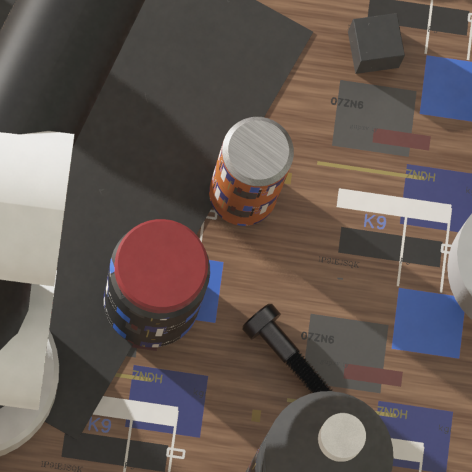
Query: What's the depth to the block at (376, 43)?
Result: 7.7 feet
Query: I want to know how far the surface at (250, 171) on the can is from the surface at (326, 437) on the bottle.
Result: 0.9 feet
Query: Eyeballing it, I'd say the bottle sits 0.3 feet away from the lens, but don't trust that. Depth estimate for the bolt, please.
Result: 7.5 feet
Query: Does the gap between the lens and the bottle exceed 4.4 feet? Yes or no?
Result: yes
